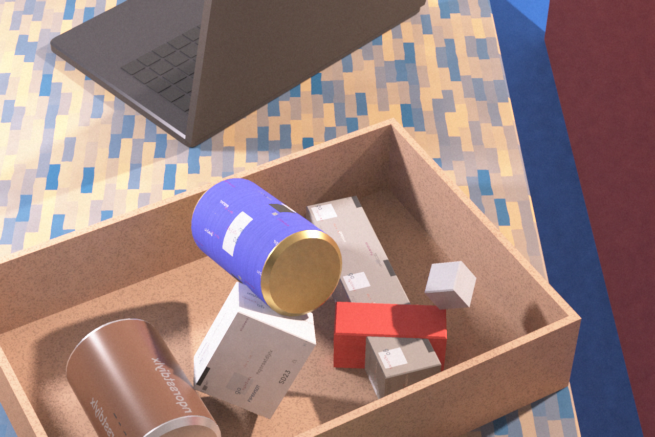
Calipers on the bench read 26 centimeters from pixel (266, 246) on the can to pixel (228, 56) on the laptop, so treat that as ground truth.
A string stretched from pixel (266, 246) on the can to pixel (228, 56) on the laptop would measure 26 centimeters.
